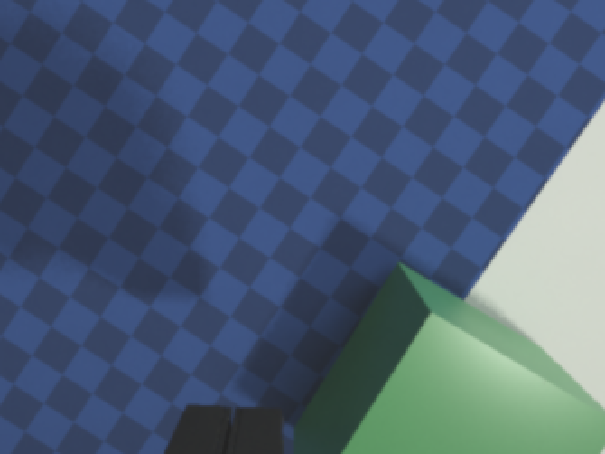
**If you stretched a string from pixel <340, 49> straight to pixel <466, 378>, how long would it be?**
9 centimetres

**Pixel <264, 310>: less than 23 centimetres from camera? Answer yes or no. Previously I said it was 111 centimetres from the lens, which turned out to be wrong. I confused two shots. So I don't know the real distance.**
Yes

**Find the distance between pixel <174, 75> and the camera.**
17 centimetres

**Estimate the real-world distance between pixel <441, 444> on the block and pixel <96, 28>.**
13 centimetres

